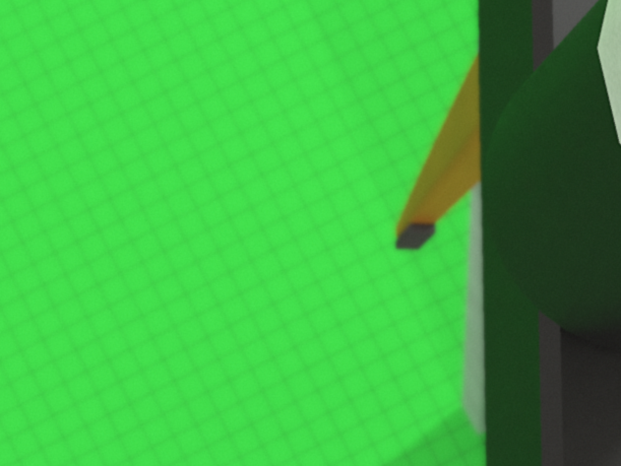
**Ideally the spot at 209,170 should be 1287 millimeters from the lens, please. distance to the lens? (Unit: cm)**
155.2

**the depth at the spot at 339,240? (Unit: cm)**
154

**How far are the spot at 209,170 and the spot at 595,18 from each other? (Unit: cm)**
123.7

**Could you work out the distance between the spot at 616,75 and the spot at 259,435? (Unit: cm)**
123.4

